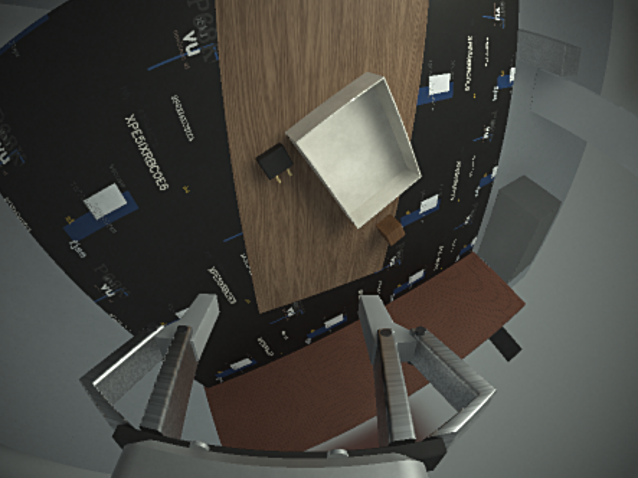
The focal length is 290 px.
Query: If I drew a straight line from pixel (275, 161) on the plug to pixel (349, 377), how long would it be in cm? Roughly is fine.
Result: Roughly 60 centimetres
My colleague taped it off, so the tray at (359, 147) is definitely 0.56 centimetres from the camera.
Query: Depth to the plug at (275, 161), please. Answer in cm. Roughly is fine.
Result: Roughly 38 centimetres
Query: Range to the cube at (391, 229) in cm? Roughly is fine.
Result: Roughly 56 centimetres
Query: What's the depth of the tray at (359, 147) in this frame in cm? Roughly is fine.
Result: Roughly 44 centimetres. The 0.56 centimetres figure must have the wrong number or unit.
